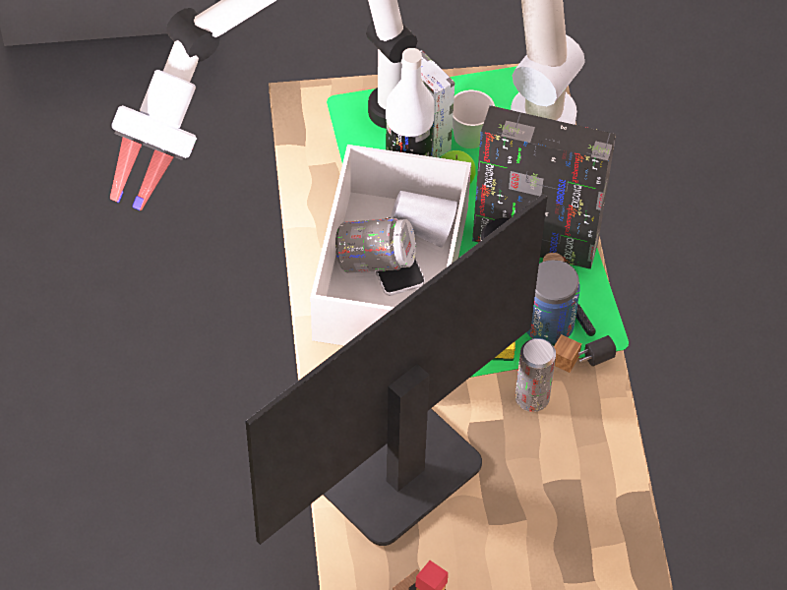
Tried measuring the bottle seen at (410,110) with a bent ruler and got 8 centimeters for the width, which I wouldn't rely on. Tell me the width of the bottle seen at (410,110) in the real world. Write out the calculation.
Distance from the camera ≈ 323.0 cm
Opposite edges: (386, 101), (434, 103)
Apparent size = √((434 - 386)² + (103 - 101)²) = 48 px
Focal length ≈ 2060 px
Real size = distance from the camera × apparent size / focal length = 323.0 × 48 / 2060 = 7.5 cm
